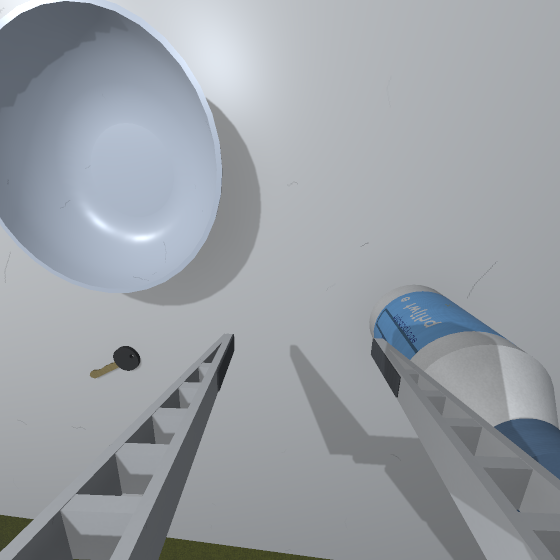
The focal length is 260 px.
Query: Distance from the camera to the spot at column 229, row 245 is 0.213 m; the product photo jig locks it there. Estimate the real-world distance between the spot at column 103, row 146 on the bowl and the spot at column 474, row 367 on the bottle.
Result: 0.271 m.
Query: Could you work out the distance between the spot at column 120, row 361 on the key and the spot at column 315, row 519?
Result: 0.27 m.
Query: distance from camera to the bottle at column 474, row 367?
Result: 0.115 m.
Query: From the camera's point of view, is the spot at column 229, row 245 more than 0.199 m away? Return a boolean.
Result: True
